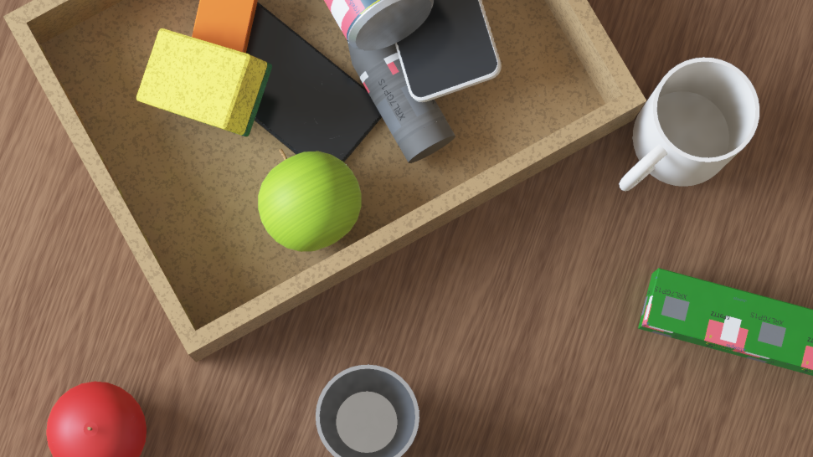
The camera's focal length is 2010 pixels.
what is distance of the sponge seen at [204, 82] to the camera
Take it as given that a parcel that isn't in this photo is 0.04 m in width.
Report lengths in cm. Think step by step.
Physical size ≈ 6.0 cm
Opposite edges: (191, 119), (216, 44)
Size in the image = √((216 - 191)² + (119 - 44)²) = 79 px
Distance from the camera = focal length × physical size / size in the image = 2010 × 6.0 / 79 = 152.7 cm
